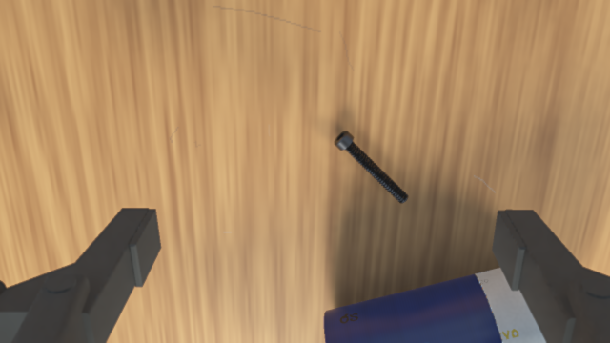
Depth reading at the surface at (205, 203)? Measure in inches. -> 5.9in
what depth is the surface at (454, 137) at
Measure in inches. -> 5.6in
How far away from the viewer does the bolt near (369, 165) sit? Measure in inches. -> 5.5in
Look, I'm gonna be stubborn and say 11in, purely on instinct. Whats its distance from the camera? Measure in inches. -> 5.5in
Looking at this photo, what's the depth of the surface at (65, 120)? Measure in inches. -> 5.5in
